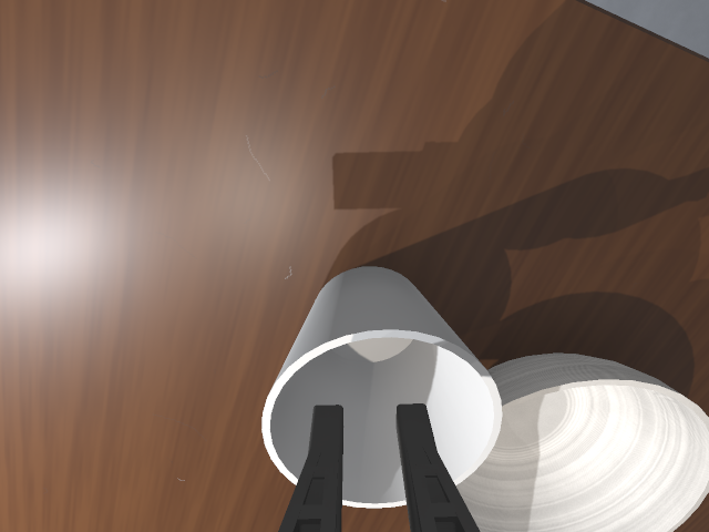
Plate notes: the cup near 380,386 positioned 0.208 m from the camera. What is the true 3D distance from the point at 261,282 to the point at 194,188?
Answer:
0.056 m
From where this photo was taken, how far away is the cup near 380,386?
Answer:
0.208 m
